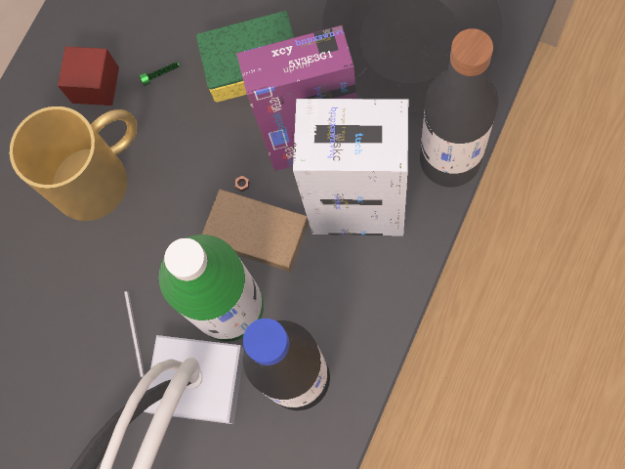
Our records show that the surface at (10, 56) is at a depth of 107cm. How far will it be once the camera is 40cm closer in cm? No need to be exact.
67cm.

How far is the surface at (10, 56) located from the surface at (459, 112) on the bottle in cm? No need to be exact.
Around 68cm.

